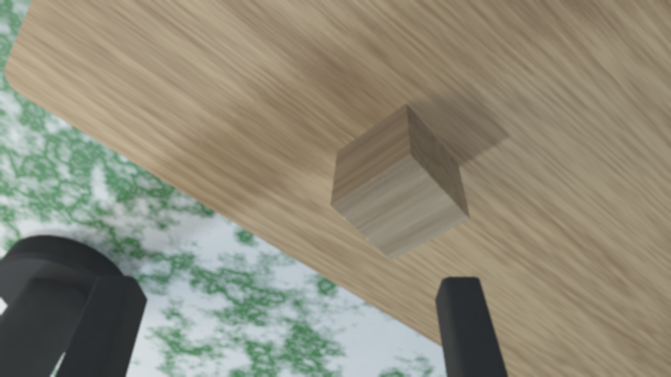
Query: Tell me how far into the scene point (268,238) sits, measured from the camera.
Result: Around 0.329 m
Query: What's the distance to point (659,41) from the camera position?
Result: Around 0.232 m
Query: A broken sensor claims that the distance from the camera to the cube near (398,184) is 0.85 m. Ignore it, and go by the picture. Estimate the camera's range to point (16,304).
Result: Around 0.322 m
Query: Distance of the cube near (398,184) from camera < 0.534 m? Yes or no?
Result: Yes
